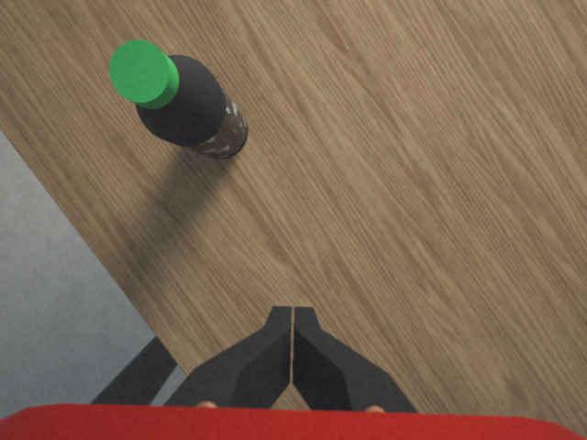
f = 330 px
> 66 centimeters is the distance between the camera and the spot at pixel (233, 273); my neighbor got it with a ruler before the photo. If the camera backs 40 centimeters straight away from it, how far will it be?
106 centimeters.
